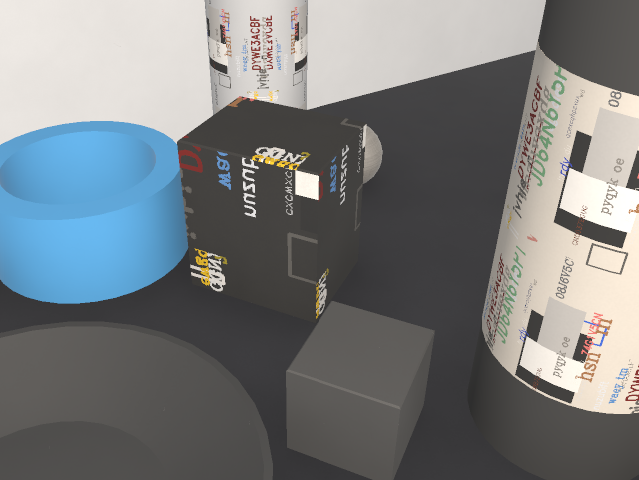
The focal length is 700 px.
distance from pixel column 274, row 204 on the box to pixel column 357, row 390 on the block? Estimated: 97 millimeters.
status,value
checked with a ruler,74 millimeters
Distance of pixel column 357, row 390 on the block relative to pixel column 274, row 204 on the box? The stated value is 74 millimeters.
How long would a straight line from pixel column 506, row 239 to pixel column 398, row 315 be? 82 millimeters
